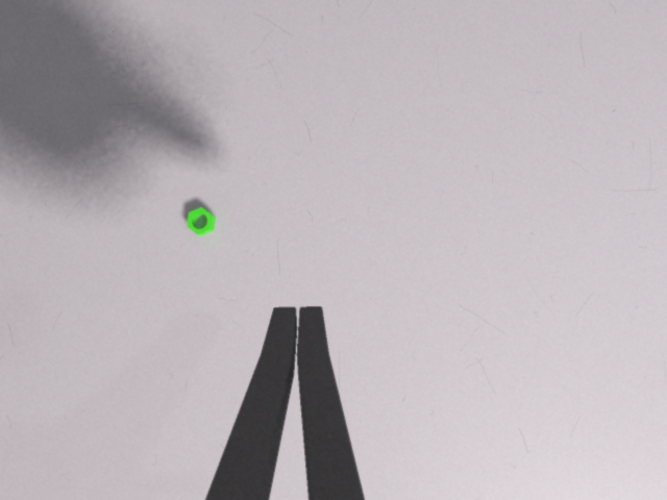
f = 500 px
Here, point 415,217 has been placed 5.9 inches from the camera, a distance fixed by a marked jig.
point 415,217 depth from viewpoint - 5.9 inches
